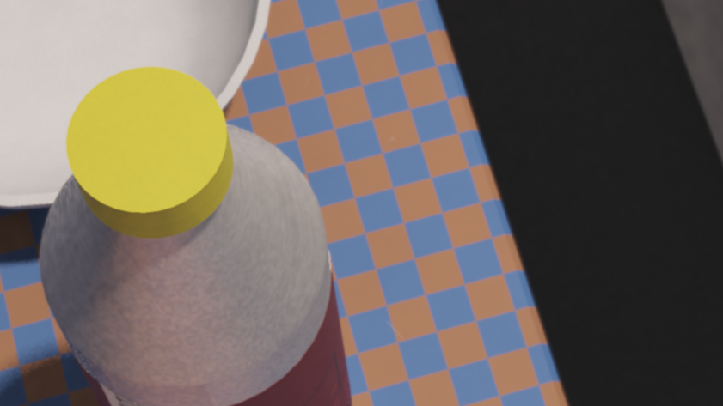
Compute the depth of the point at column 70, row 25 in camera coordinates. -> about 60.6cm
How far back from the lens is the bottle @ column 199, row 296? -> about 41.5cm
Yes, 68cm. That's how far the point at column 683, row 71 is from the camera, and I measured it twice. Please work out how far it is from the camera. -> 68cm
